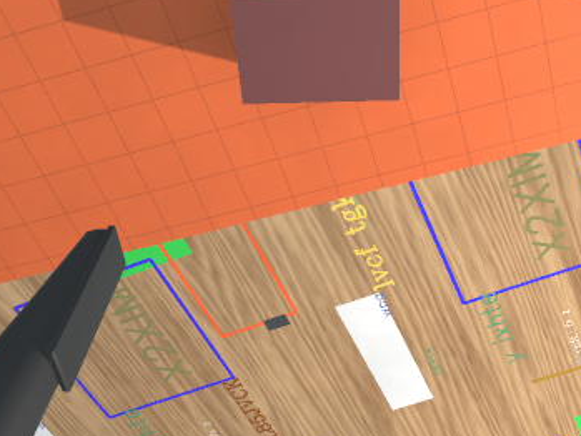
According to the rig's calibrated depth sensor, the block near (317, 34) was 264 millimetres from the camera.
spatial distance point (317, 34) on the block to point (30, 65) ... 142 millimetres
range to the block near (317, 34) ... 264 millimetres
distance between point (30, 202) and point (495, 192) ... 235 millimetres
